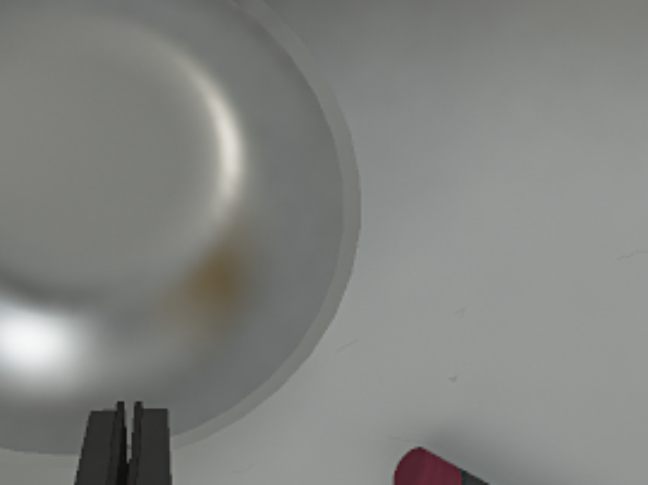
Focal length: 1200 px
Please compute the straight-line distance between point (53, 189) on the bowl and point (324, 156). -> ~5.7 cm
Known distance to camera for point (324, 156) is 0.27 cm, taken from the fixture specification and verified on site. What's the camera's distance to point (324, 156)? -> Roughly 21.3 cm. The 0.27 cm figure must have the wrong number or unit.
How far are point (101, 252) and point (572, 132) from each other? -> About 9.7 cm, straight-line.
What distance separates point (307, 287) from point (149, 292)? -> About 3.7 cm.
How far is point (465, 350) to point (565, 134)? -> It comes to 5.3 cm.
